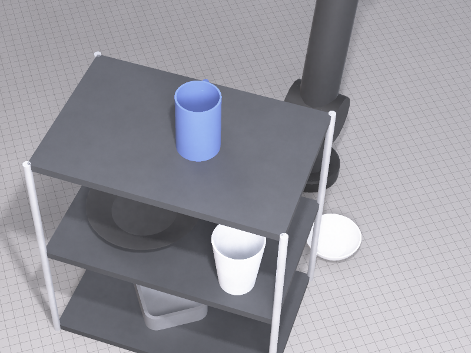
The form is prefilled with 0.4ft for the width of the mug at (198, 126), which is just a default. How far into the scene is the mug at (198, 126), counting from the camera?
about 5.1ft
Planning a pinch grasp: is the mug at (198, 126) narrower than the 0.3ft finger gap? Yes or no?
yes
